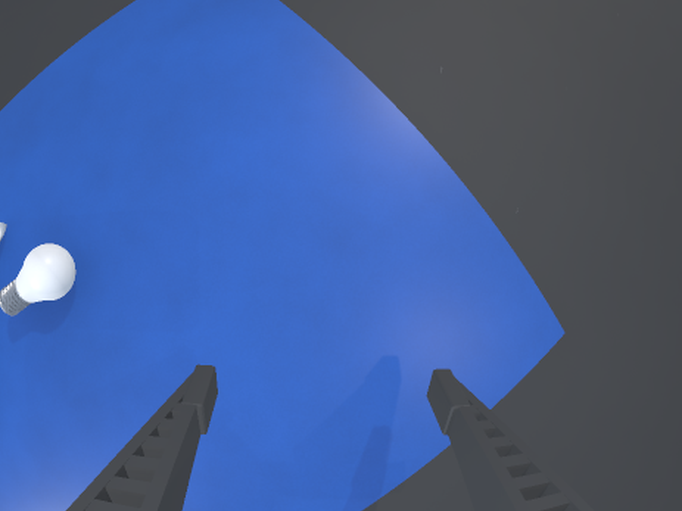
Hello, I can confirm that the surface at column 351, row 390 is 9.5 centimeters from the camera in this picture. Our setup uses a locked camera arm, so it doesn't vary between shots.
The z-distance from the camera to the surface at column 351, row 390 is 9.5 centimeters.
